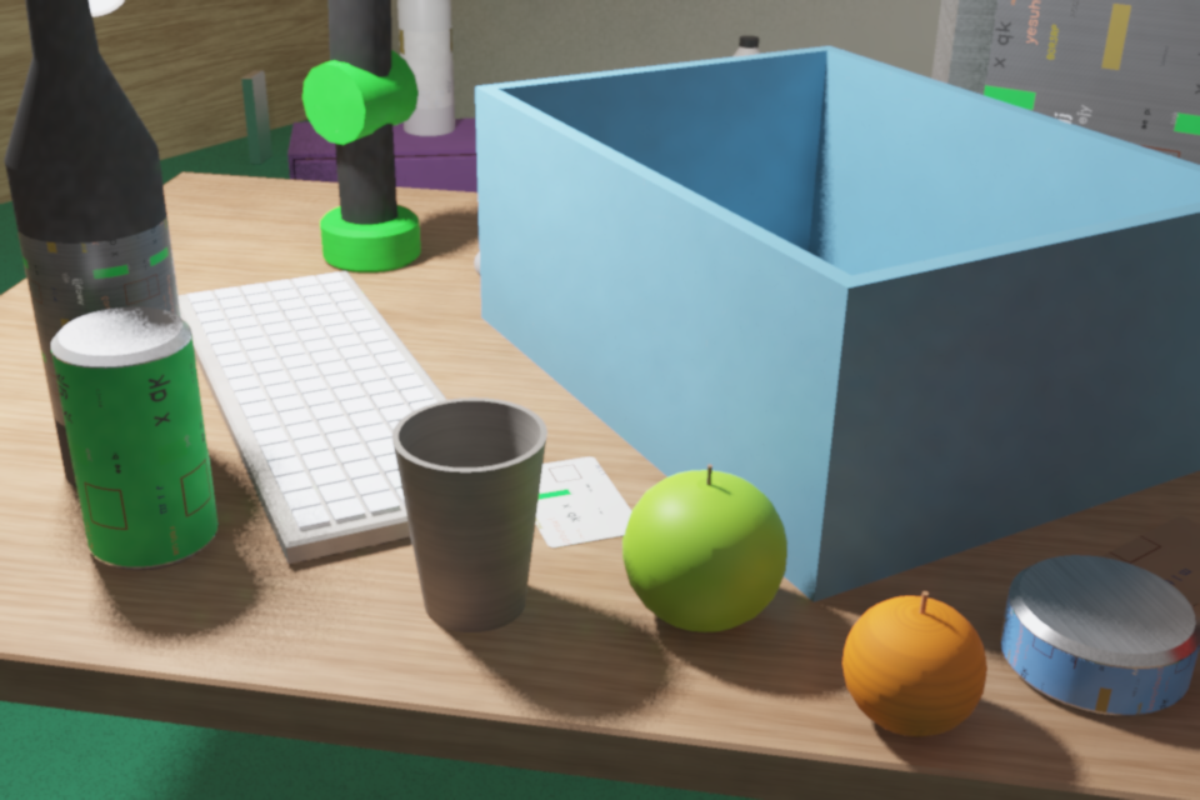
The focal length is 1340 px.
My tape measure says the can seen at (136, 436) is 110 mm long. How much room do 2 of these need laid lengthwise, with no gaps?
220 mm.
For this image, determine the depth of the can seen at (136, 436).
Around 536 mm.
